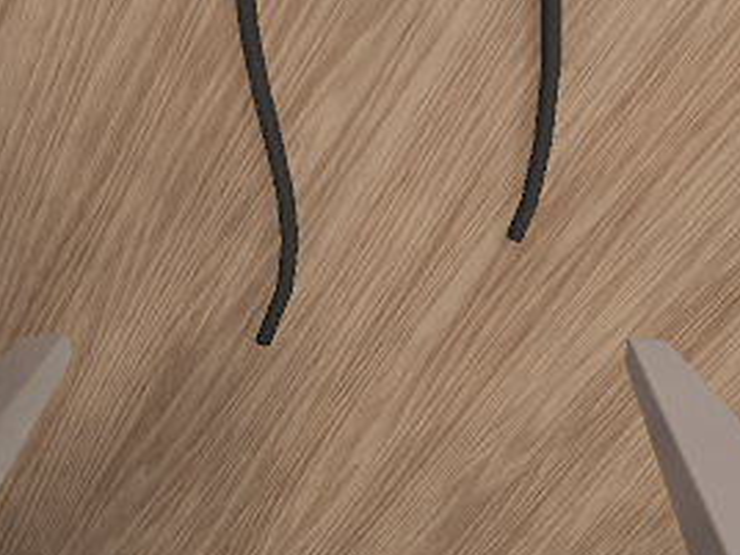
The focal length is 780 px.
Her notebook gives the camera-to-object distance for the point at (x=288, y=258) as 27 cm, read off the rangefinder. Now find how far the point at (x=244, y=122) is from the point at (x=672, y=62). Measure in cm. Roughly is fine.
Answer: 14
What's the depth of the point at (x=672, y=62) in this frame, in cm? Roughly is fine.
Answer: 23
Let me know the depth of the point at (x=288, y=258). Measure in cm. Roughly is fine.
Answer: 27
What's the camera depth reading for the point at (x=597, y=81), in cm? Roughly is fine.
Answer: 24
